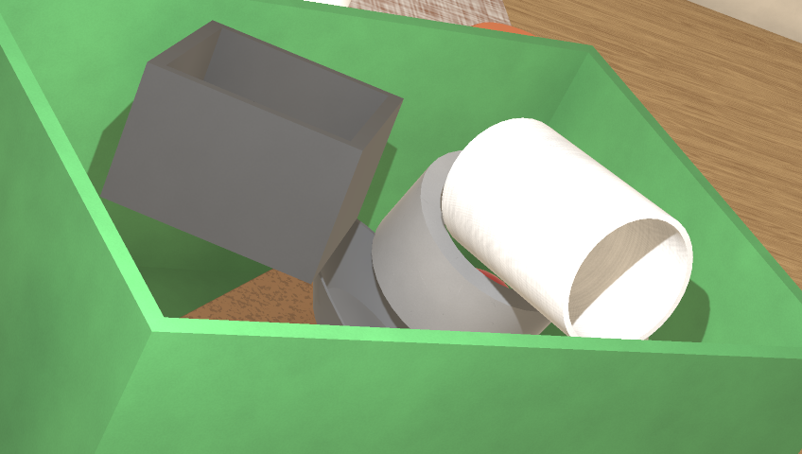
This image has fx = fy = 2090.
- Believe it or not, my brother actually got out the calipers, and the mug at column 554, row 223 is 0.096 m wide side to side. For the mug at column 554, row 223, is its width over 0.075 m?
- yes
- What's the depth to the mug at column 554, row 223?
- approximately 1.289 m
